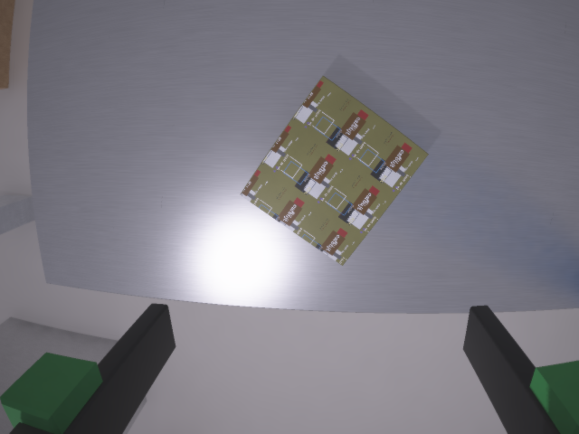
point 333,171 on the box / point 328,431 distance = 62.8 inches.
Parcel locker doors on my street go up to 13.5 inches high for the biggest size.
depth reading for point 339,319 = 56.1 inches.
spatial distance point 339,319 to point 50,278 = 44.2 inches.
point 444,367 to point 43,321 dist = 74.5 inches.
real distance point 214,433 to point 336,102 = 70.8 inches.
